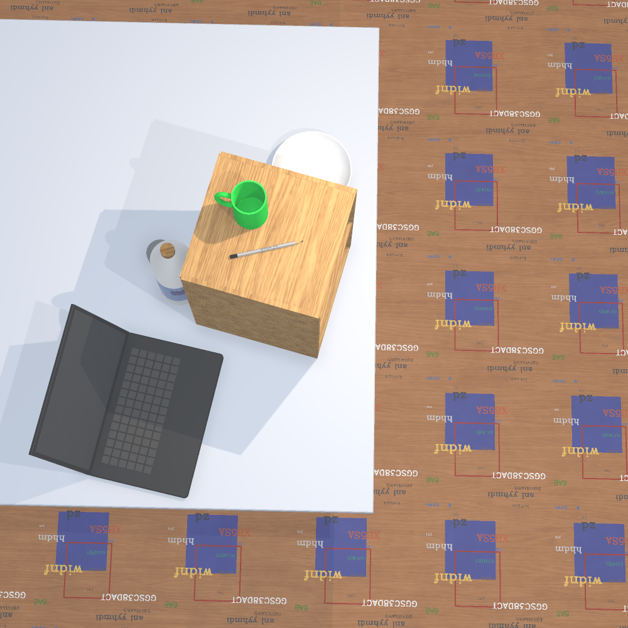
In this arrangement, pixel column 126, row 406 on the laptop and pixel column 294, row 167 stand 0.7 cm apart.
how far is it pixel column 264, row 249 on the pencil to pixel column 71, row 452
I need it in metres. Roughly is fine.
about 0.6 metres
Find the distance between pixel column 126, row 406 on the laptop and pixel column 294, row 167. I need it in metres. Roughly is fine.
That 0.7 cm doesn't fit this picture. I'd estimate 0.7 metres.
